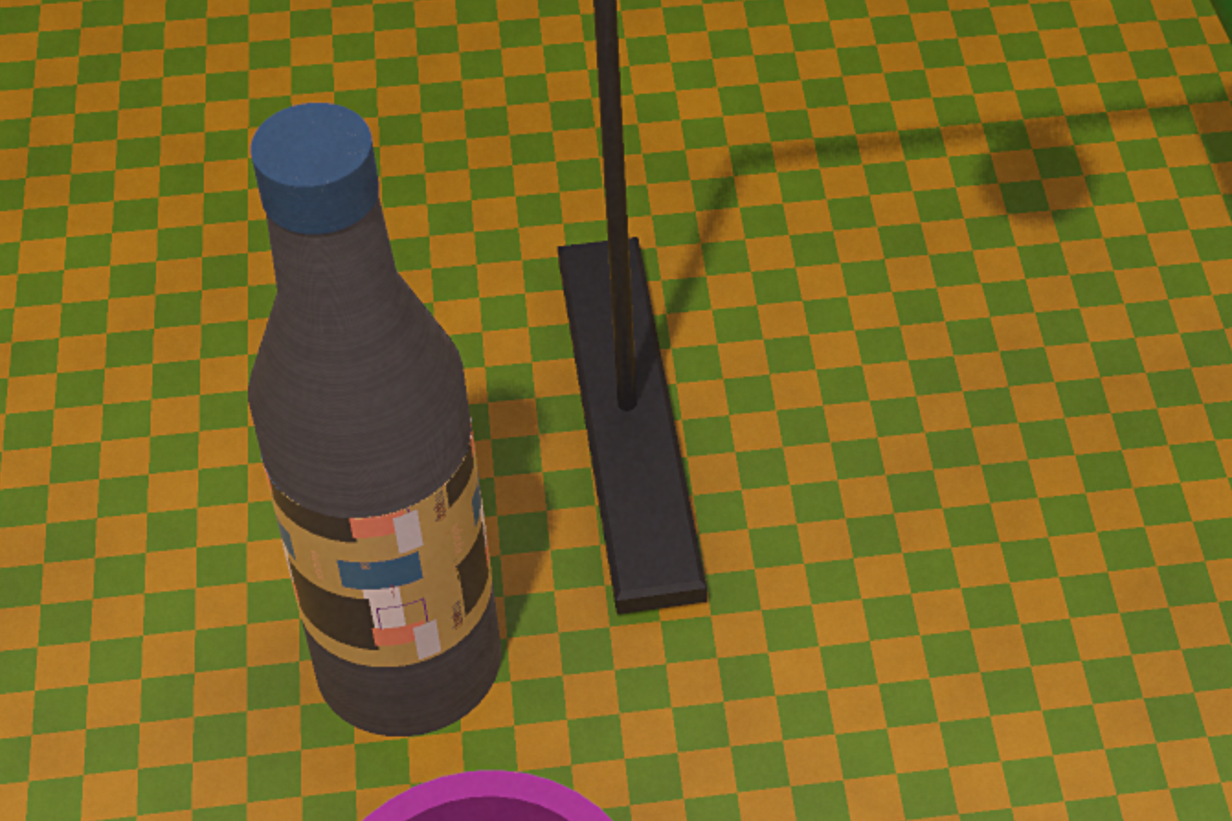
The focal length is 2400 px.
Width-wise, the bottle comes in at 5.7cm.
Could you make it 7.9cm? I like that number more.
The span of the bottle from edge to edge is 5.7cm.
